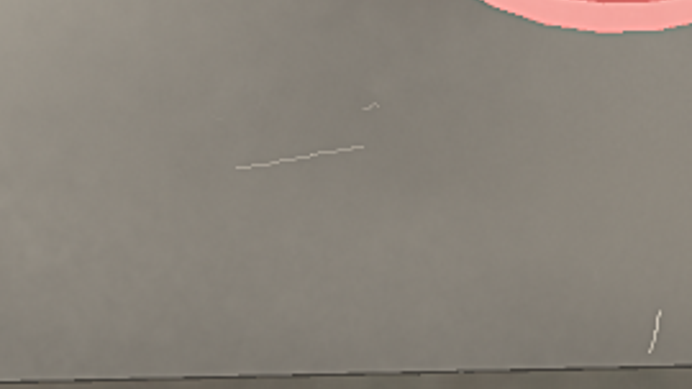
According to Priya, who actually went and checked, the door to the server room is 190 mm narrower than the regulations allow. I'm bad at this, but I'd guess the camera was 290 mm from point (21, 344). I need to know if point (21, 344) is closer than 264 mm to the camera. yes
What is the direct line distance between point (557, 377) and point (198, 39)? They're about 743 mm apart.
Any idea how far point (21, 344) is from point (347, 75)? 102 mm
